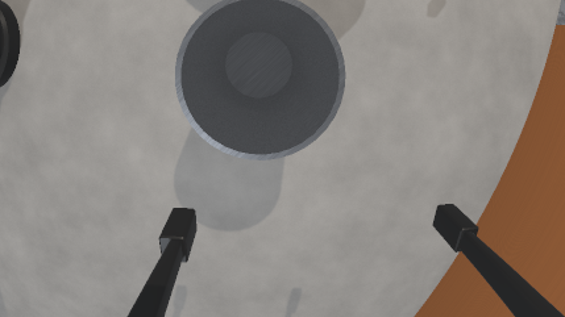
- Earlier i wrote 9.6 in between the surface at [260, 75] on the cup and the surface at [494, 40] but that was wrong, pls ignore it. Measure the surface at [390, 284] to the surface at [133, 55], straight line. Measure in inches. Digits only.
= 13
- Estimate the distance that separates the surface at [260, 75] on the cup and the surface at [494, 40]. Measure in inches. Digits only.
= 8.5
